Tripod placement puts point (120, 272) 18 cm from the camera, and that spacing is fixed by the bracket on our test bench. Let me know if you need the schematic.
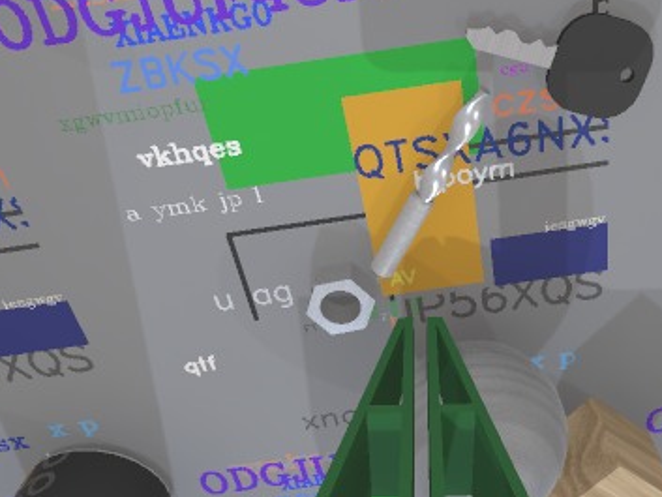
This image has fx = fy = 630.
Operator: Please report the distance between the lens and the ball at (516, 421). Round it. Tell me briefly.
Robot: It's 14 cm away.
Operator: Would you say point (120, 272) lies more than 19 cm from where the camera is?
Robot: no
